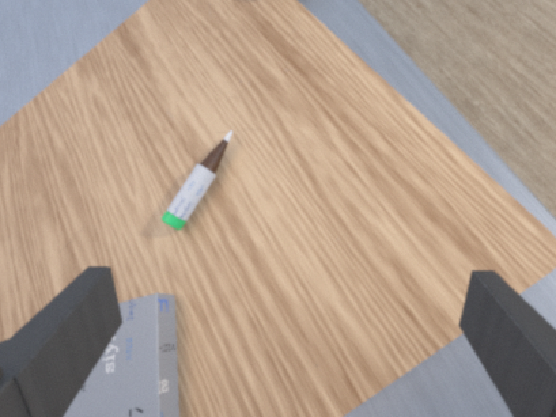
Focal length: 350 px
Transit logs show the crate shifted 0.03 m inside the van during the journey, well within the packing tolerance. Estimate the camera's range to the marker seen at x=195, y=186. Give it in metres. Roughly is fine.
around 0.27 m
